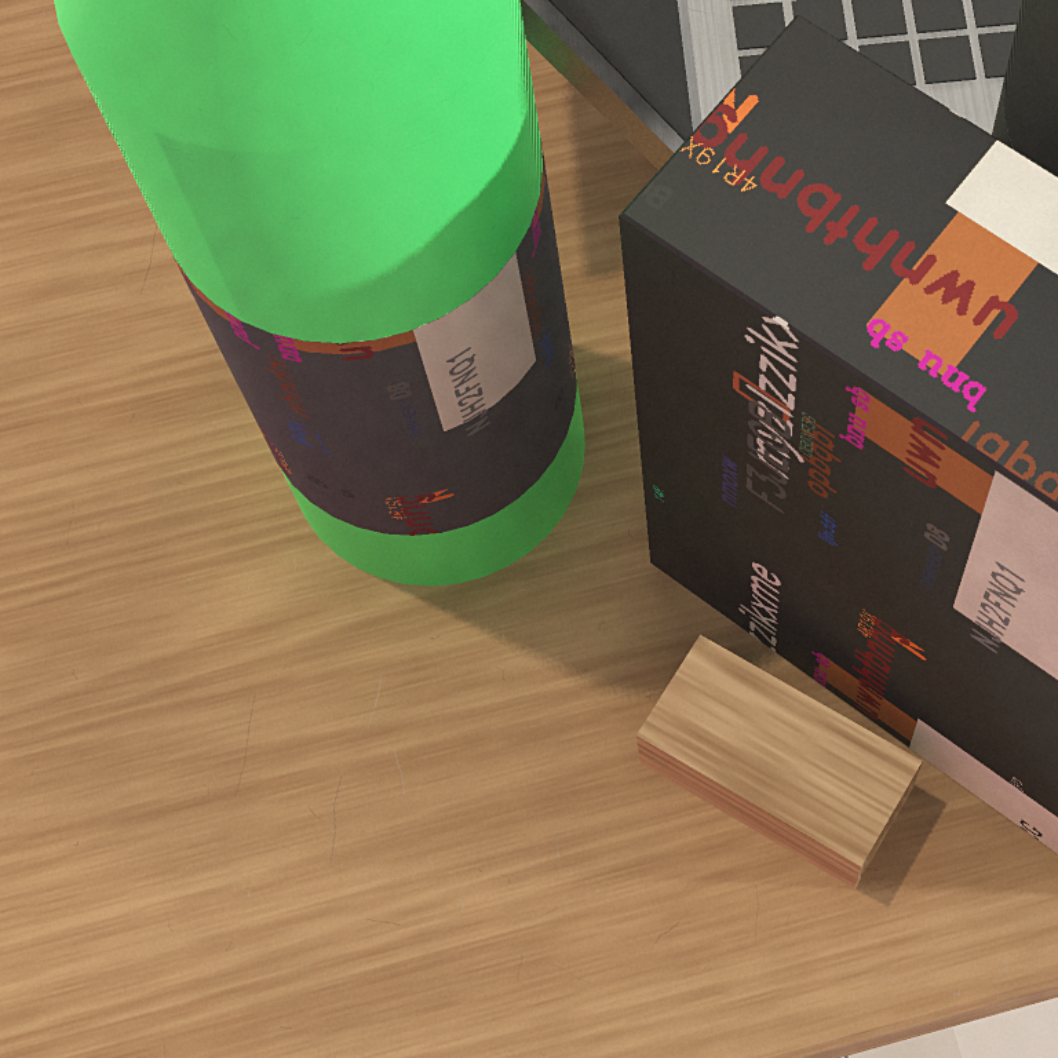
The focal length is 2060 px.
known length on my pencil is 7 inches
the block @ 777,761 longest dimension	3 inches
